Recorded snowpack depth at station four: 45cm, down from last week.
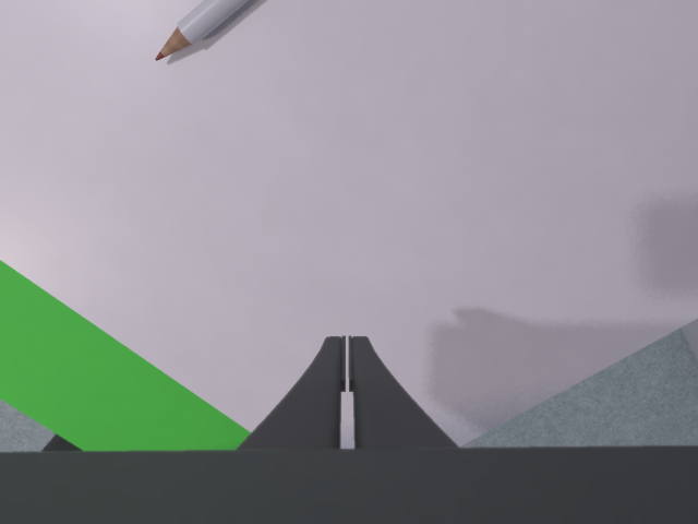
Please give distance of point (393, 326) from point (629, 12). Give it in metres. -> About 0.195 m
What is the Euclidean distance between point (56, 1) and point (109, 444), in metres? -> About 0.306 m
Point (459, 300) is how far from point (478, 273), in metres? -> About 0.021 m
